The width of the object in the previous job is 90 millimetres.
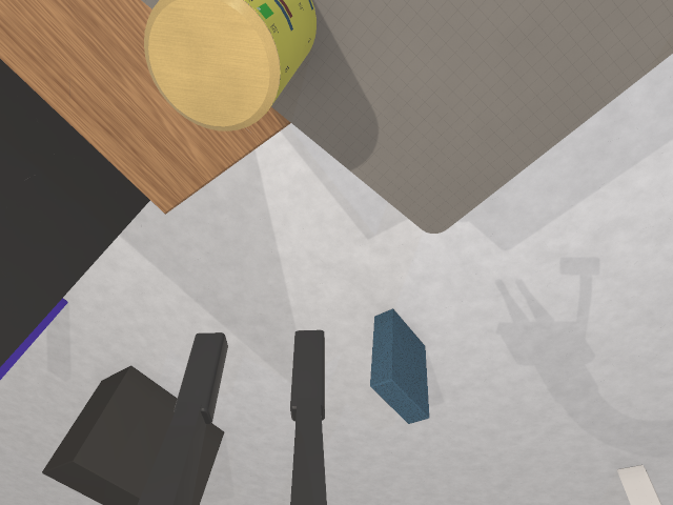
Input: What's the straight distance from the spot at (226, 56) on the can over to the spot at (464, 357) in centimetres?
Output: 159.6
